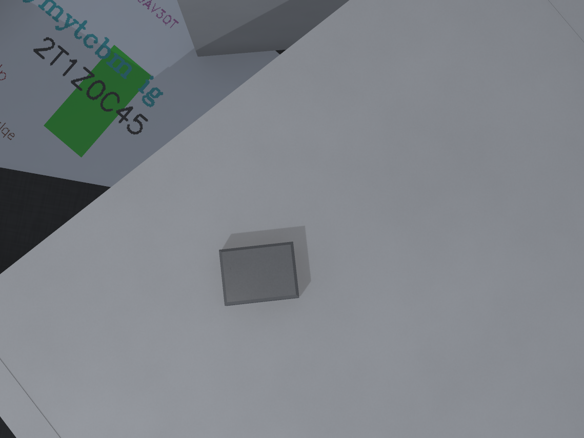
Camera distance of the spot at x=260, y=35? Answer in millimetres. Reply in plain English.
That's 734 millimeters.
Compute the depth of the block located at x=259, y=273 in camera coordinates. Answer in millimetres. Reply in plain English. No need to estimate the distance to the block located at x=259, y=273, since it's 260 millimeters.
It's 260 millimeters.
